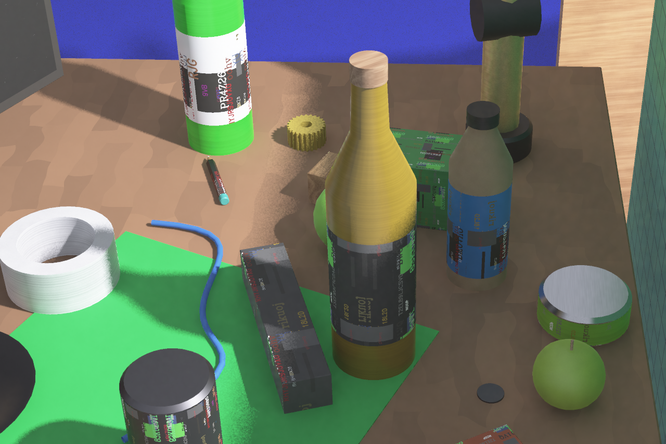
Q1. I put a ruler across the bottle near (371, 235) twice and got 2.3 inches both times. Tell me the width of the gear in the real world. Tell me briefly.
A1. In reality, the gear is 1.3 inches wide.

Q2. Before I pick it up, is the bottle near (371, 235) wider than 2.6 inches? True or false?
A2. False

